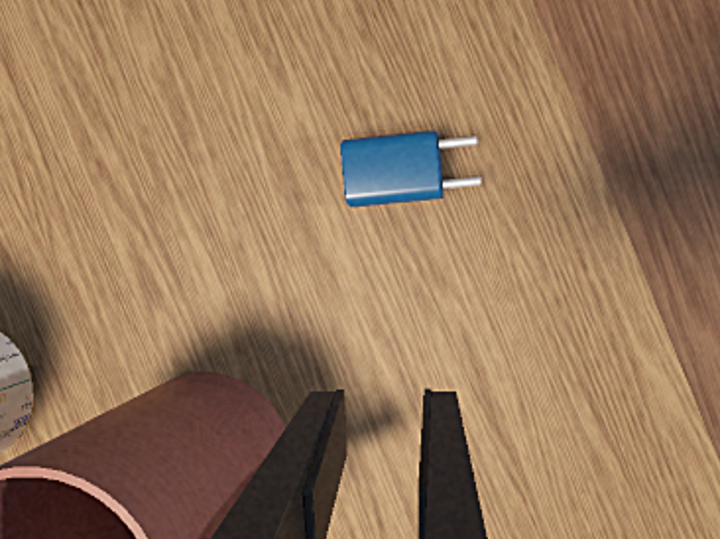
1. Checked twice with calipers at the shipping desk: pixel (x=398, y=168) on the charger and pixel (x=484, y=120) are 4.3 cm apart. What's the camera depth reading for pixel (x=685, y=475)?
About 22.6 cm
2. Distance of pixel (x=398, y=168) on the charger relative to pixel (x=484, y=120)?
4.3 cm
